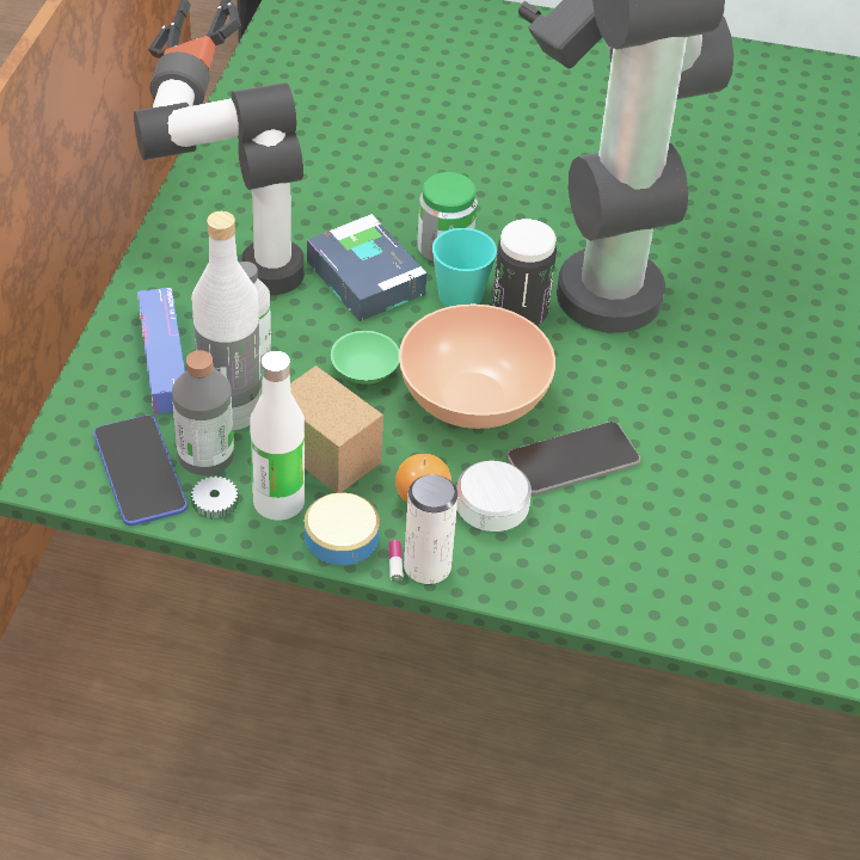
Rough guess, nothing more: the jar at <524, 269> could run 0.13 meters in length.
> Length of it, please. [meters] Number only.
0.12
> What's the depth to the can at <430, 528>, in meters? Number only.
1.88
